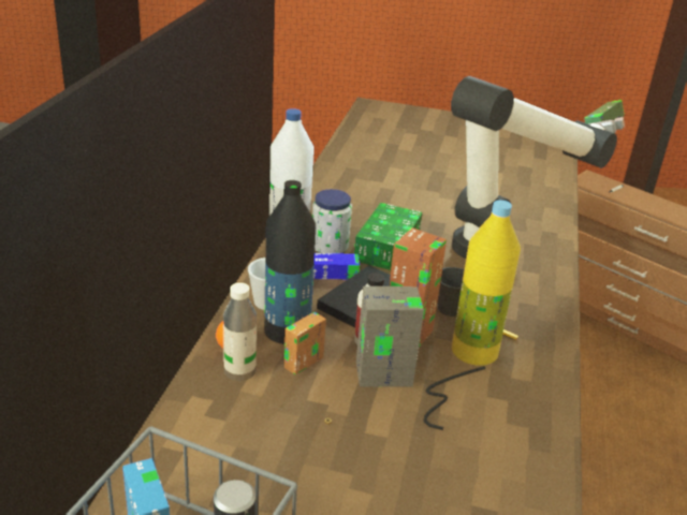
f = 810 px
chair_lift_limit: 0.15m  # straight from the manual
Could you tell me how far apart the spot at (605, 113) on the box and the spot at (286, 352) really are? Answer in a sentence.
From the spot at (605, 113) on the box to the spot at (286, 352) it is 1.16m.
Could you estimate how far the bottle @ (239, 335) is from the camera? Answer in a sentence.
The bottle @ (239, 335) is at a depth of 1.36m.
